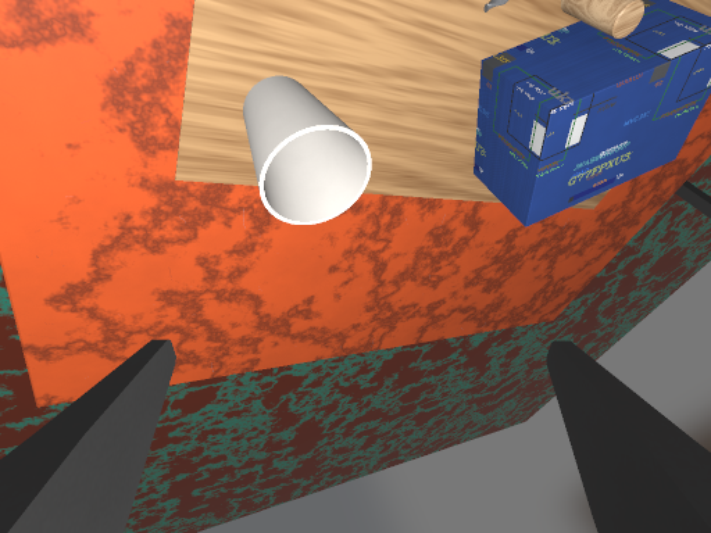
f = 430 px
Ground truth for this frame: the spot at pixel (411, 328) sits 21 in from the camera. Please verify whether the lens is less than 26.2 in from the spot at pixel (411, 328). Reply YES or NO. YES
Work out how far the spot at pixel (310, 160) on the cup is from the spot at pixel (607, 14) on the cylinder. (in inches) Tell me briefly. Straight line: 7.7 in.
